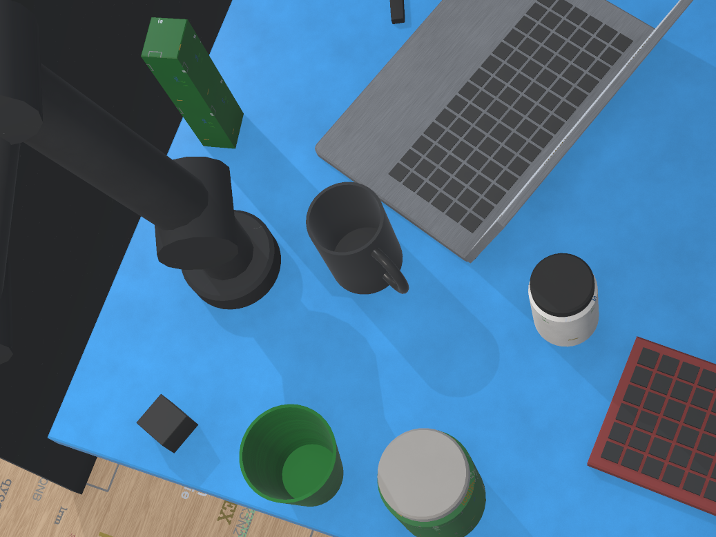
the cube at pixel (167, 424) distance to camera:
119.7cm
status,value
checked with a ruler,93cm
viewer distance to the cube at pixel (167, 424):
93cm
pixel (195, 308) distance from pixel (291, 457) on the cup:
15cm
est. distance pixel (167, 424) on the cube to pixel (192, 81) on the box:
25.8cm
